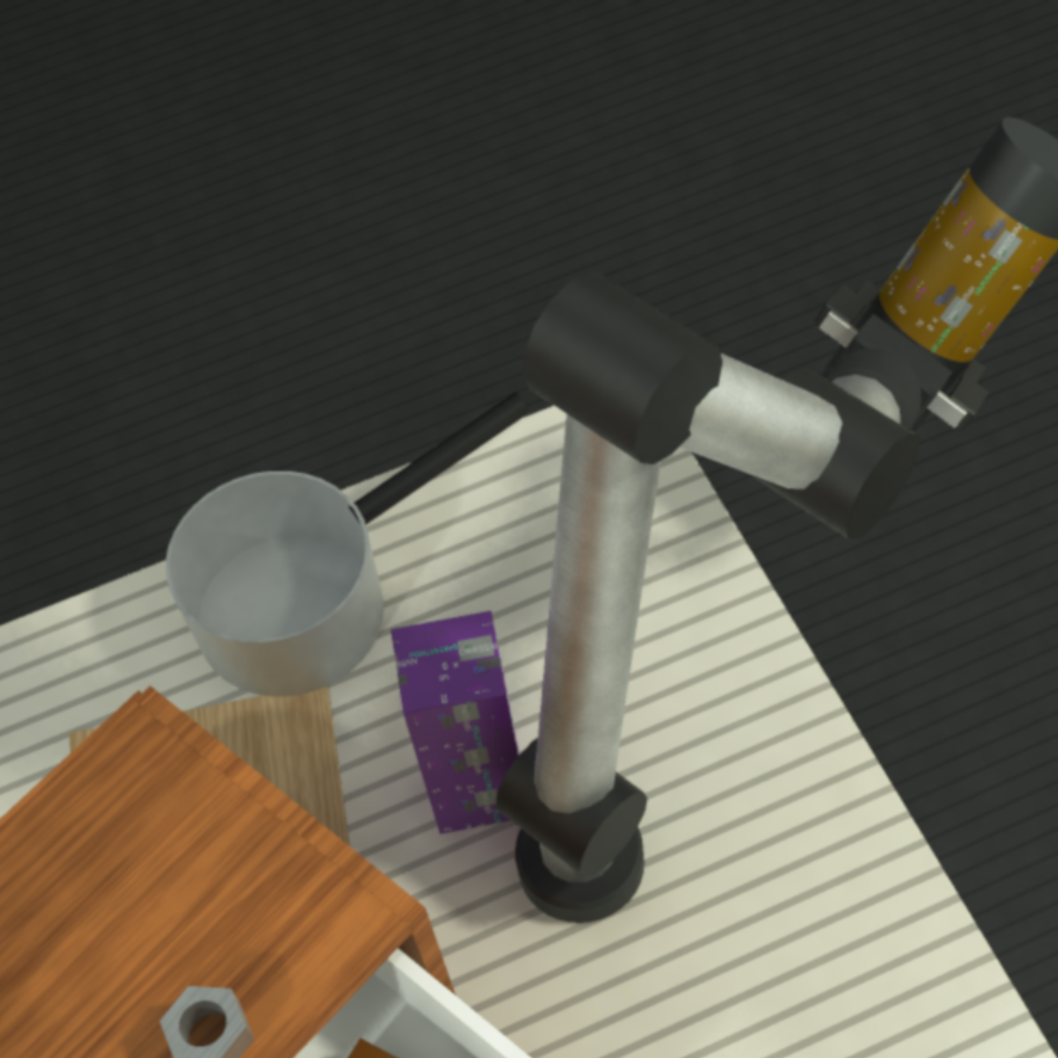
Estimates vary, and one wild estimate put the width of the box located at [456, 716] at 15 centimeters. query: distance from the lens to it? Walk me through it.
True size ≈ 7.6 cm
Edges: (410, 732), (511, 712)
Size in pixels = √((511 − 410)² + (732 − 712)²) = 103 px
Focal length ≈ 1900 px
Distance from the camera = focal length × true size ÷ size in pixels = 1900 × 7.6 ÷ 103 = 140.2 cm
